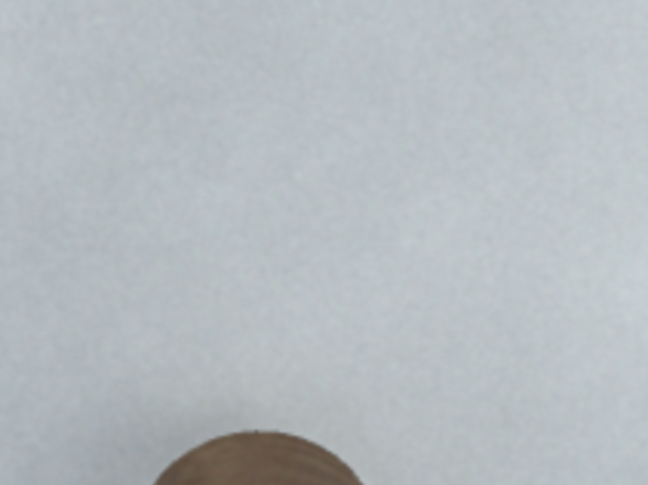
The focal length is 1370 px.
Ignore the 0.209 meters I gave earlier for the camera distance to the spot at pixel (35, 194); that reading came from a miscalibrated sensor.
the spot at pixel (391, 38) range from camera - 0.207 meters.
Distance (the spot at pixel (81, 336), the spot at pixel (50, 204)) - 0.021 meters.
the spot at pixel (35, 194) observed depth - 0.205 meters.
